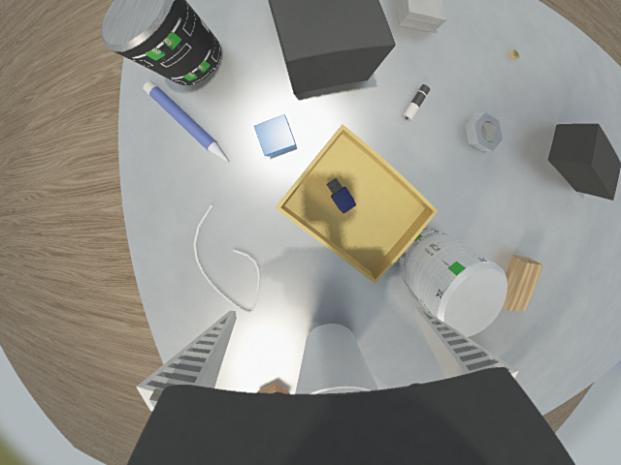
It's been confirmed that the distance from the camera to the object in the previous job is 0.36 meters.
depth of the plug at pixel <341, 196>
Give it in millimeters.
254 mm

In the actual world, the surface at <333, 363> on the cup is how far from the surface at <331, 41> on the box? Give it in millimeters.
267 mm

